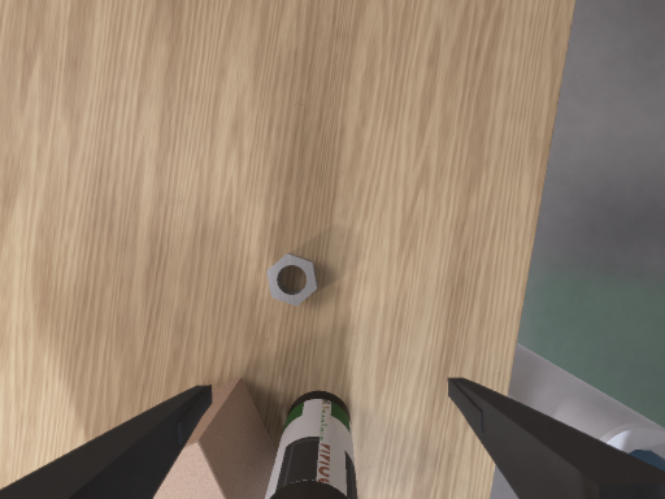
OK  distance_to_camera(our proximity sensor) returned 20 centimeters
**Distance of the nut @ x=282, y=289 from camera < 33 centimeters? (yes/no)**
yes

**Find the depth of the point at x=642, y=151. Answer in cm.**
roughly 110 centimeters

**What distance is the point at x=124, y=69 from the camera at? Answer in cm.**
roughly 28 centimeters

